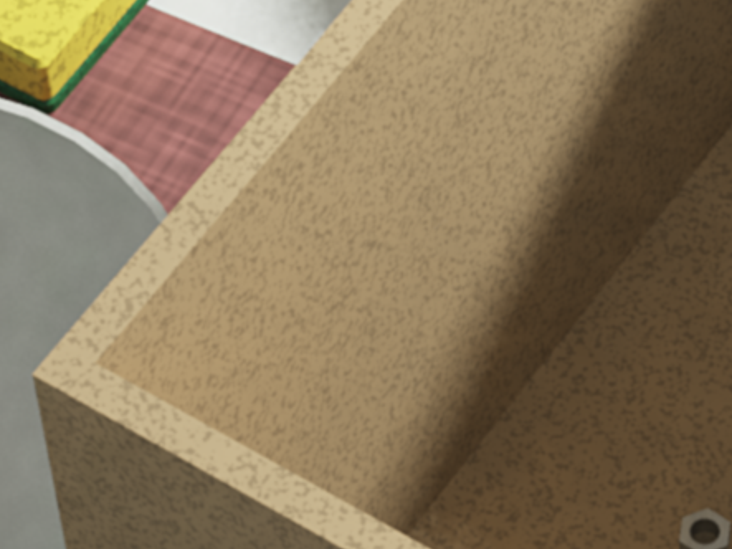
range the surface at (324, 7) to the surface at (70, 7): 3 inches
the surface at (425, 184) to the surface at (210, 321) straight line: 3.8 inches
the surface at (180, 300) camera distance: 46.9 inches
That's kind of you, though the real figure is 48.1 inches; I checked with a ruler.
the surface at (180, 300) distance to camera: 48.1 inches
